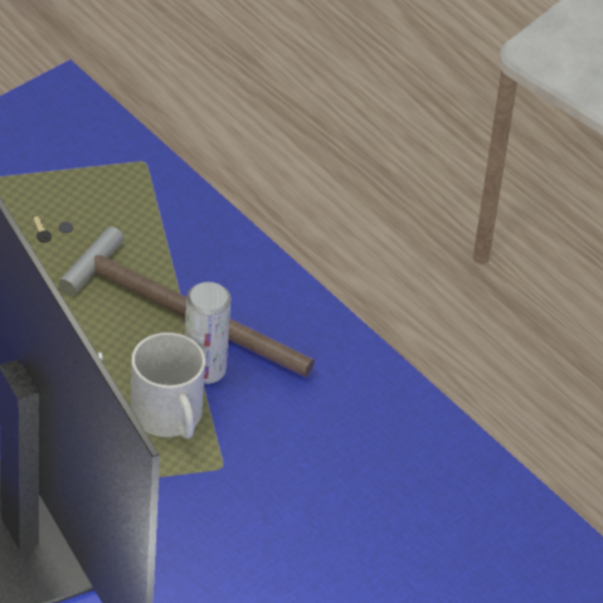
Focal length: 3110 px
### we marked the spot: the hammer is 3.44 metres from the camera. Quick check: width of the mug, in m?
0.08

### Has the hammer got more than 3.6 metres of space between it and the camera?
no

